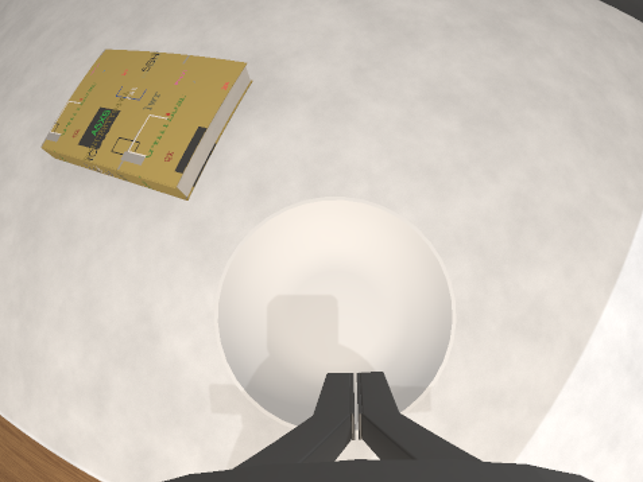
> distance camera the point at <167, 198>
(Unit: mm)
339 mm.
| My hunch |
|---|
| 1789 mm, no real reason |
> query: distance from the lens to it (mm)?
339 mm.
